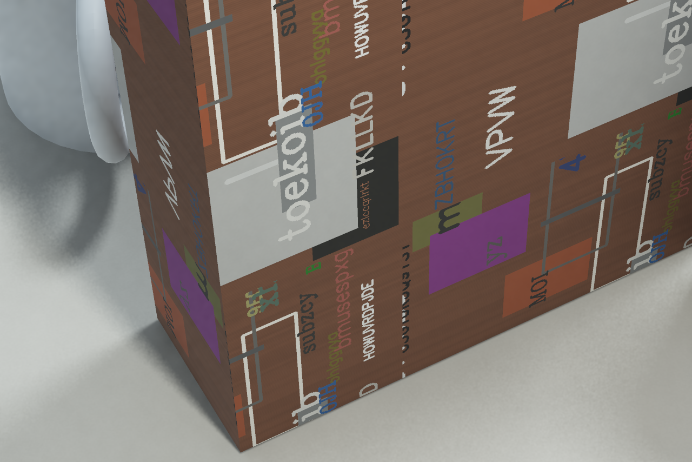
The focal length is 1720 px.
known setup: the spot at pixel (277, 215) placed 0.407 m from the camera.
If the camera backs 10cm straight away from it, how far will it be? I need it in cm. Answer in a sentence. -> That comes to 50.7cm.
